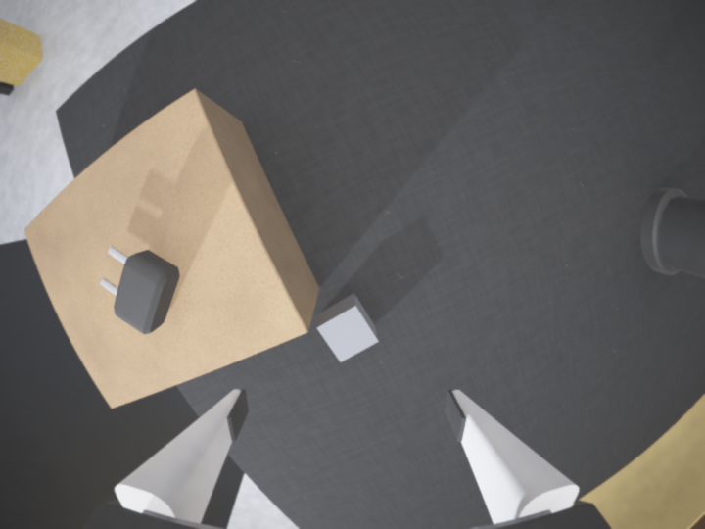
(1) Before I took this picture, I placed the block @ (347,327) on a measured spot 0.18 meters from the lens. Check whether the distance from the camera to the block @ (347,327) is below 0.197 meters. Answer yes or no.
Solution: yes
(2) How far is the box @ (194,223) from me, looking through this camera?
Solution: The depth at the box @ (194,223) is 0.123 meters.
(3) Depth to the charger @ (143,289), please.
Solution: Along the camera's viewing axis, the charger @ (143,289) is 0.109 meters out.
